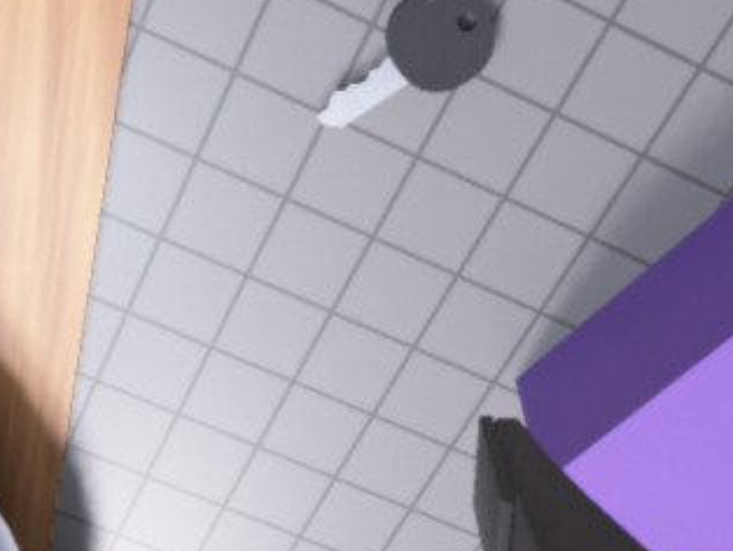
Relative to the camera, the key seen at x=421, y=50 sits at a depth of 197 millimeters.
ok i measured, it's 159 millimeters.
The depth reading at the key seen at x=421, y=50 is 159 millimeters.
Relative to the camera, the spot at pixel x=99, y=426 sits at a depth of 198 millimeters.
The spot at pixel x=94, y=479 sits 204 millimeters from the camera.
